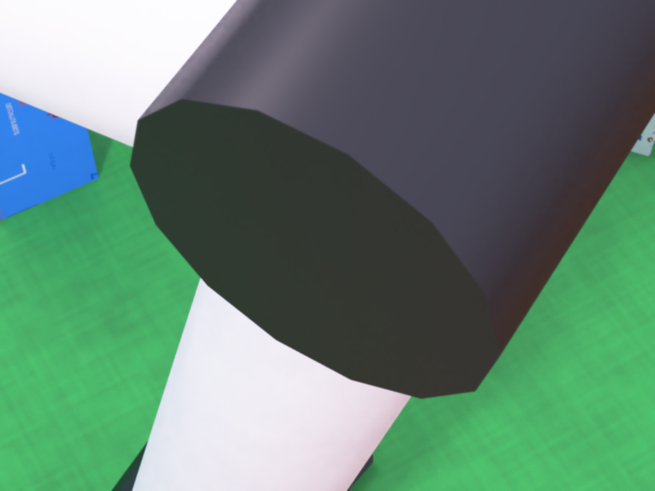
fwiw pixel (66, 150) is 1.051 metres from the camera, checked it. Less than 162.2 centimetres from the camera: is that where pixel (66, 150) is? Yes
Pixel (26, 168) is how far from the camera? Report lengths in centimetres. 104.5 centimetres from the camera.
